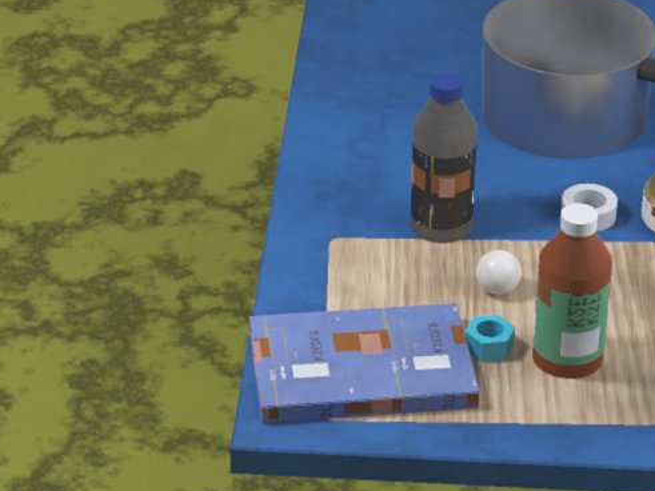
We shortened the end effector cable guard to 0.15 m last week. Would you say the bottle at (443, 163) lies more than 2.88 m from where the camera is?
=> No
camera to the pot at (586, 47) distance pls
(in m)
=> Approximately 2.34 m
